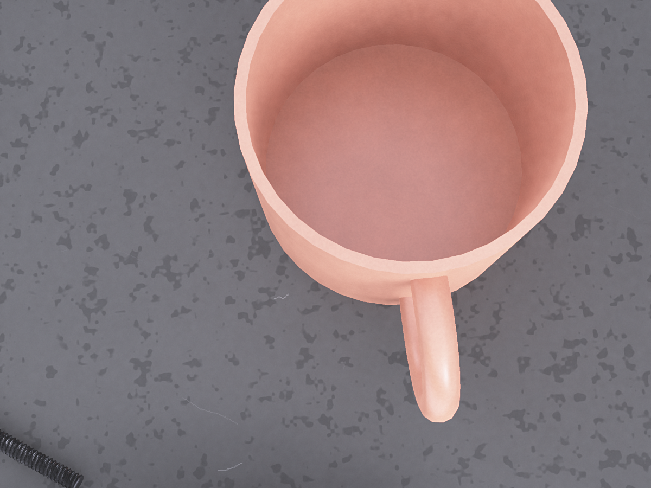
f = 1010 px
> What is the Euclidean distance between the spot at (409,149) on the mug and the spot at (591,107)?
62 millimeters.
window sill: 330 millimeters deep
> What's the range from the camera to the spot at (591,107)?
330 millimeters.
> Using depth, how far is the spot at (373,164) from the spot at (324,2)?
62 millimeters.
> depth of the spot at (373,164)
323 millimeters.
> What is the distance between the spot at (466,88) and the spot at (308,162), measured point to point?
57 millimeters.
